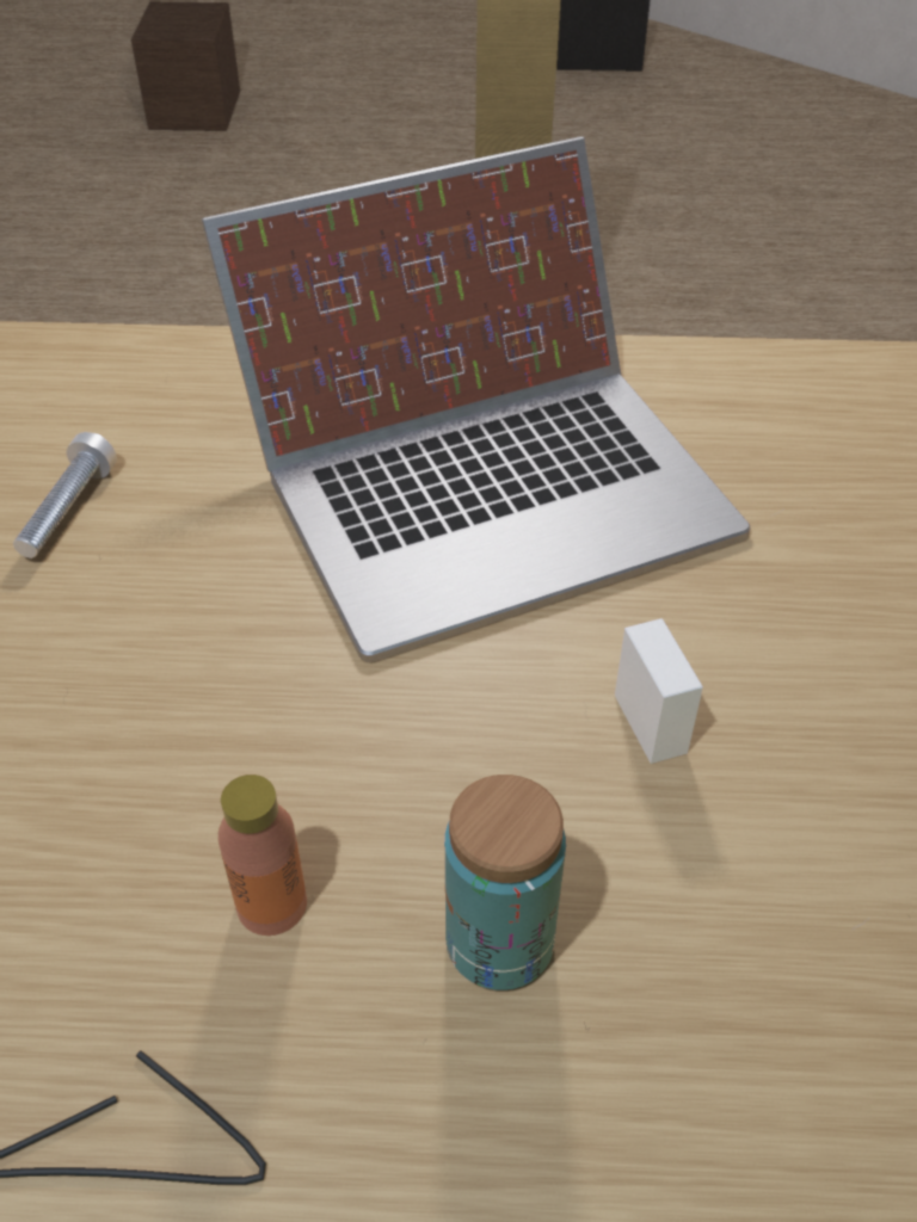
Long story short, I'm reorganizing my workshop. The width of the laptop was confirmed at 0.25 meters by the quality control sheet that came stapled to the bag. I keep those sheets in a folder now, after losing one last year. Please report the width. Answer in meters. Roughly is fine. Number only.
0.25
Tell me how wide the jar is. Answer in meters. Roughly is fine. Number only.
0.05
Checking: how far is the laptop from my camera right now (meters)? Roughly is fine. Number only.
0.8
